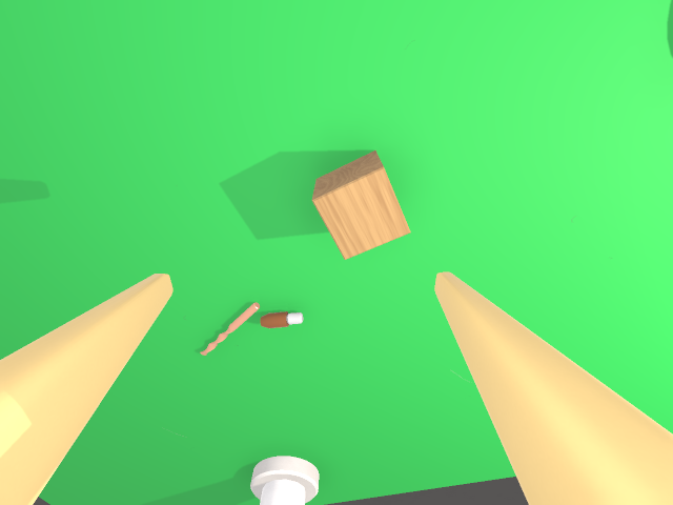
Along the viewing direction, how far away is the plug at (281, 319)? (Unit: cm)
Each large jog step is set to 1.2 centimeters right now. About 29 centimeters
